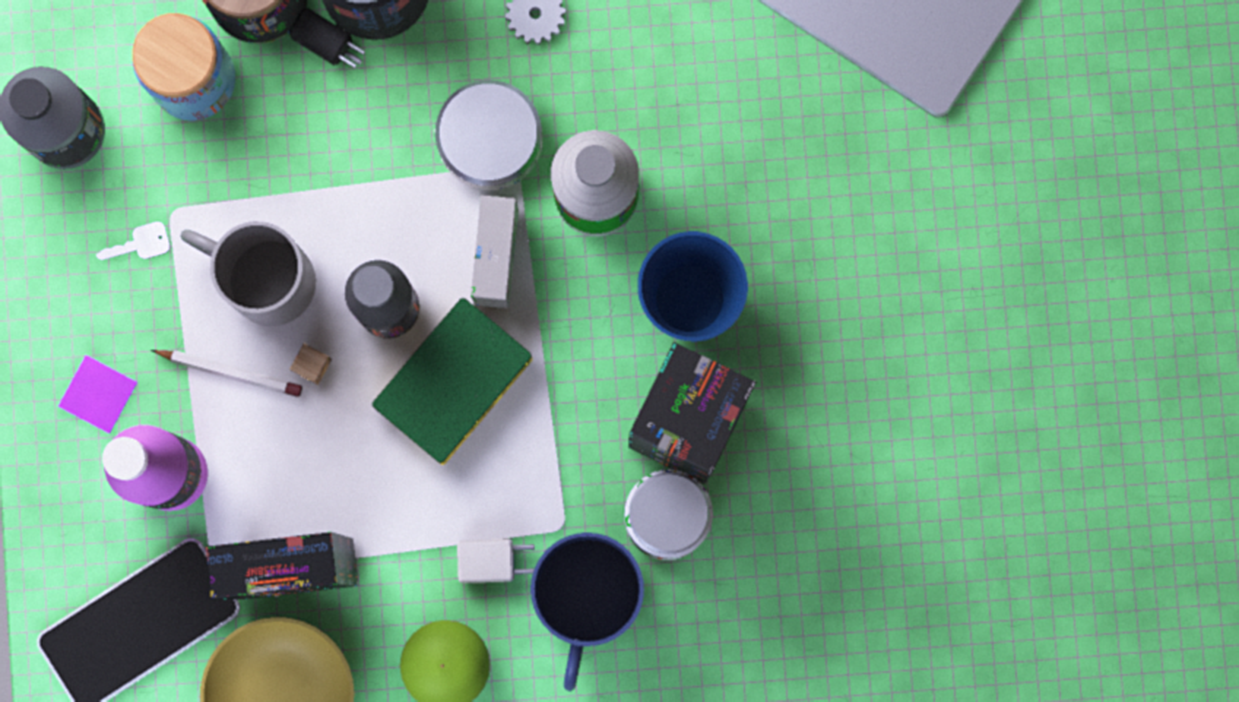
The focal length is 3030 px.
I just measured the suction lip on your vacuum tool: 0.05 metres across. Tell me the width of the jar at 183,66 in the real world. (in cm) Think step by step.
Distance from the camera ≈ 233.1 cm
Edge pixels: (152, 96), (213, 35)
Apparent size = √((213 − 152)² + (96 − 35)²) = 86 px
Physical size = distance from the camera × apparent size / focal length = 233.1 × 86 / 3030 = 6.6 cm
